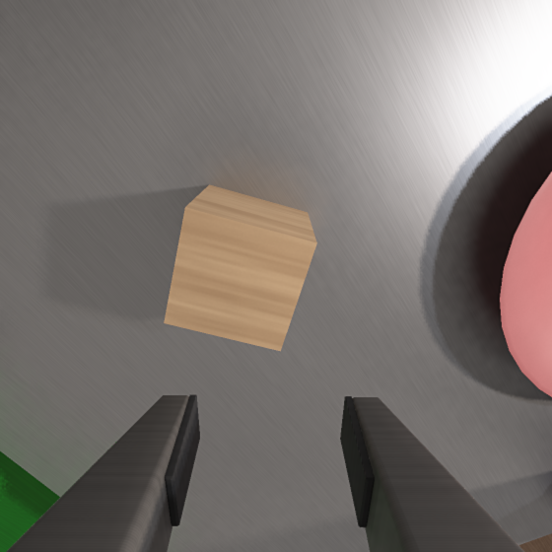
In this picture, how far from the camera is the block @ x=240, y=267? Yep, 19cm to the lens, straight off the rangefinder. 19cm
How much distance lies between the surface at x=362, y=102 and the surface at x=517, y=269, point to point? 14.3cm
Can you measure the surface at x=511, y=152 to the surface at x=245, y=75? 17cm
